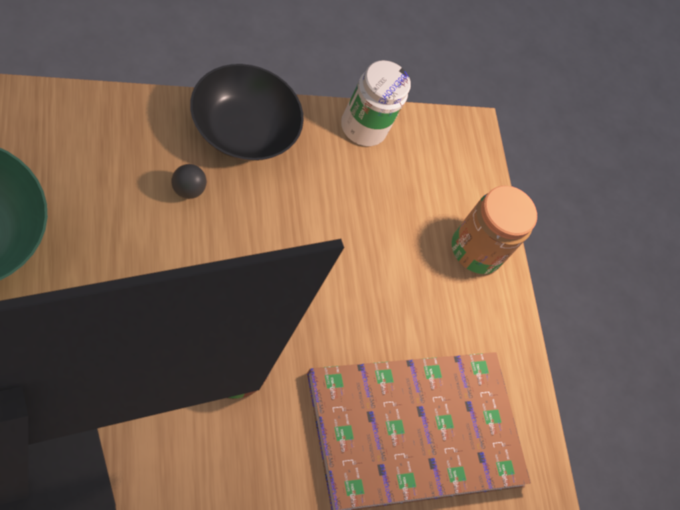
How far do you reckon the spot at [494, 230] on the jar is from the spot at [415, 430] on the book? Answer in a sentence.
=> That's roughly 25.9 cm.
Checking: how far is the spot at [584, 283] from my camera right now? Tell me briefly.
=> 226.3 cm or so.
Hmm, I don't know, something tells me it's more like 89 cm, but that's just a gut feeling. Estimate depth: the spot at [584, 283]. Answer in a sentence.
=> Its depth is about 226.3 cm.
